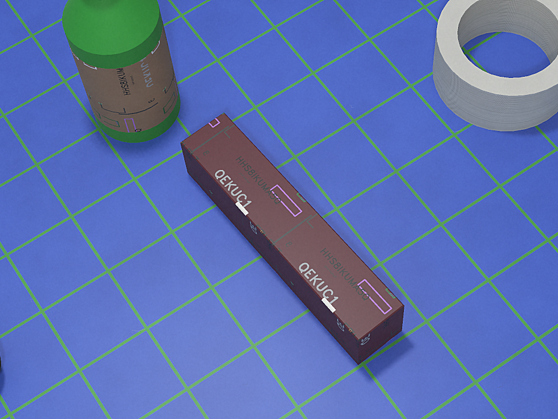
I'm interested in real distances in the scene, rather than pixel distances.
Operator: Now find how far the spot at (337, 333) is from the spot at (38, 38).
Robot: 13.9 inches.
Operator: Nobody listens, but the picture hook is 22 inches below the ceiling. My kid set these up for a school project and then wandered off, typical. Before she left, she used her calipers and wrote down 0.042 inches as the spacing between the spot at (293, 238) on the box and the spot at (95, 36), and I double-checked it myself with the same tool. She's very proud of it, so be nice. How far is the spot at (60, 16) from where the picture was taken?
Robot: 37.5 inches.
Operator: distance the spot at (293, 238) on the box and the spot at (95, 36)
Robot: 0.042 inches can't be right. It looks like about 7.4 inches.
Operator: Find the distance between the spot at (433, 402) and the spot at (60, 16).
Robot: 17 inches.
